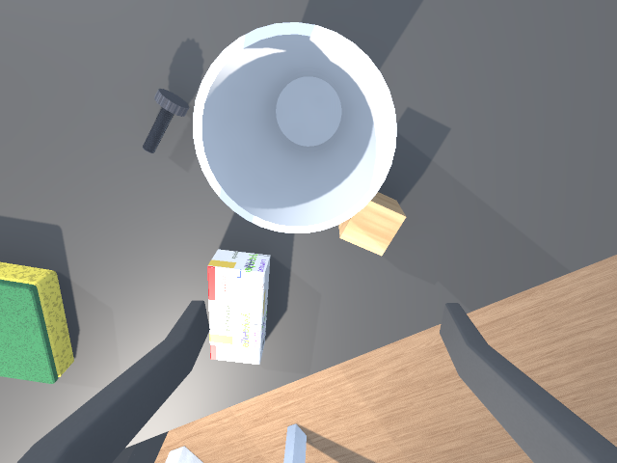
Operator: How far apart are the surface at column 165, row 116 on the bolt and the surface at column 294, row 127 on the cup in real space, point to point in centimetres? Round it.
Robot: 8
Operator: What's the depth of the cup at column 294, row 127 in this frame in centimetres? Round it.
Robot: 21
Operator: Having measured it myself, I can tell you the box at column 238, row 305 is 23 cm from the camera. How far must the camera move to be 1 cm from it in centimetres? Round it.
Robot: 22
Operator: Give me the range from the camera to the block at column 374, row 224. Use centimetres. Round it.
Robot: 19
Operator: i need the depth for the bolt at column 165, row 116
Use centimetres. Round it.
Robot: 19
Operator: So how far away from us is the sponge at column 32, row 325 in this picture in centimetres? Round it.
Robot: 25
